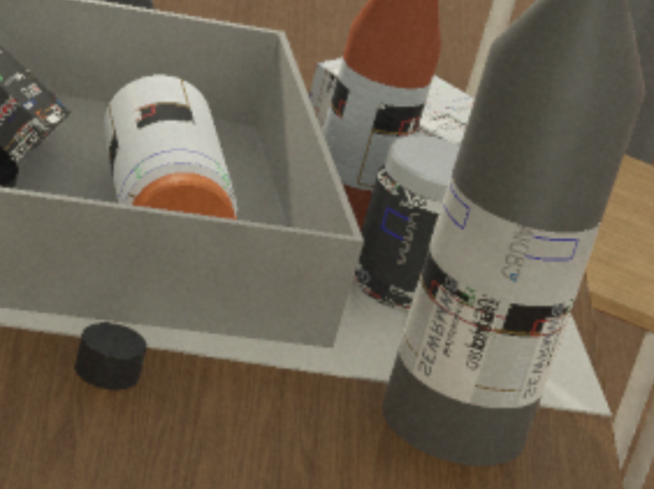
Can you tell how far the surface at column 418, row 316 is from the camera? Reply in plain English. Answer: Seen from the camera, the surface at column 418, row 316 lies at a depth of 1.3 m.
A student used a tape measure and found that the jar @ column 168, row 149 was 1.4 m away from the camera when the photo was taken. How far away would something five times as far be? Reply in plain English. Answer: Going by the figure you gave, it's 7 m.
